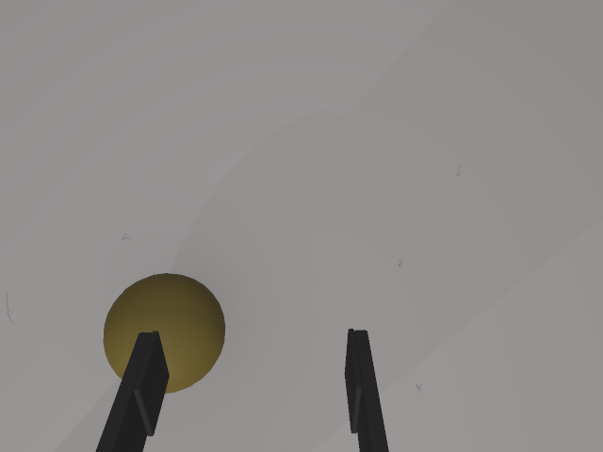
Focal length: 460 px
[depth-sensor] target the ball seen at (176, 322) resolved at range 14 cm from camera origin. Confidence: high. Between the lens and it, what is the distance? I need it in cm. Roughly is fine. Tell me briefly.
Depth: 14 cm.
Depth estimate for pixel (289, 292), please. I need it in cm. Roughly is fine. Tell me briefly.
The depth is 17 cm.
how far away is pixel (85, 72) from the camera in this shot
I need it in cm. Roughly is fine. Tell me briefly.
It's 17 cm away.
